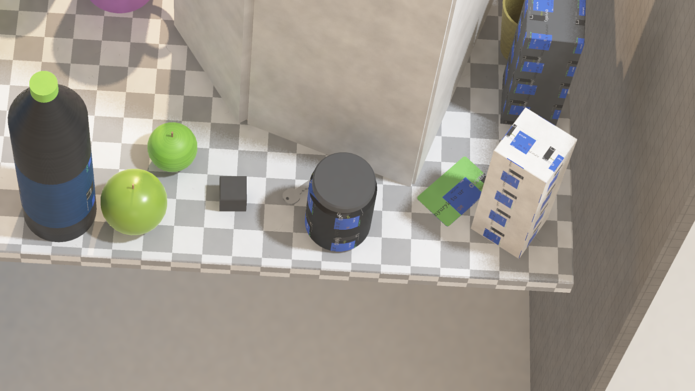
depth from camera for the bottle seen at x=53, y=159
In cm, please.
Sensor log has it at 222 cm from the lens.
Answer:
222 cm
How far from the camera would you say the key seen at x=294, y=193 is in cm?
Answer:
246 cm
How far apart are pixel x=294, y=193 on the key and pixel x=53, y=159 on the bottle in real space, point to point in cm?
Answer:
36 cm
